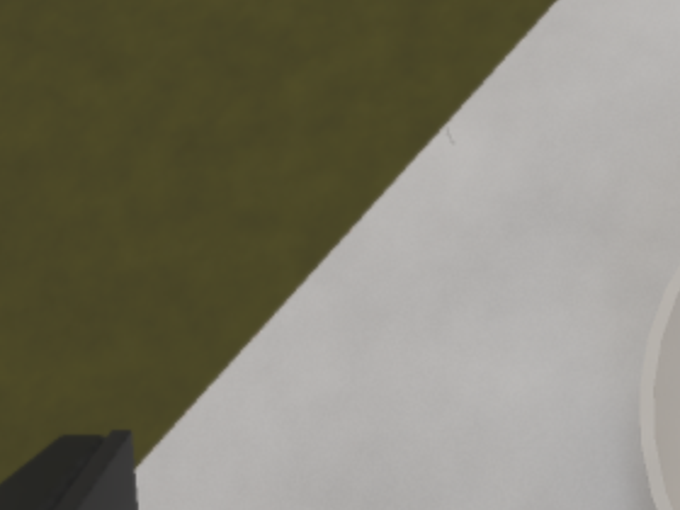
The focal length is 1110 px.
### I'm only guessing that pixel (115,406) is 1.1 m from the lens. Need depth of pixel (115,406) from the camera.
1.44 m.

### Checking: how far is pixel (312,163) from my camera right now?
1.51 m.

